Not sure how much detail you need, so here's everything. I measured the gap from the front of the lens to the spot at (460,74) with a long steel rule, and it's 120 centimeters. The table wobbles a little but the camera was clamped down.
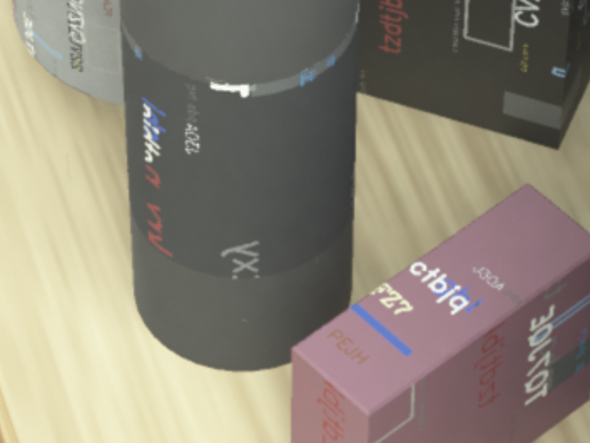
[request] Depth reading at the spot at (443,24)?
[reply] The camera is 118.6 centimeters from the spot at (443,24).
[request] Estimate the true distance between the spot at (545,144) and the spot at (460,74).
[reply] Straight line: 3.6 centimeters.
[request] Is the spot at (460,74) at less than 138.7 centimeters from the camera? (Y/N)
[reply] Y
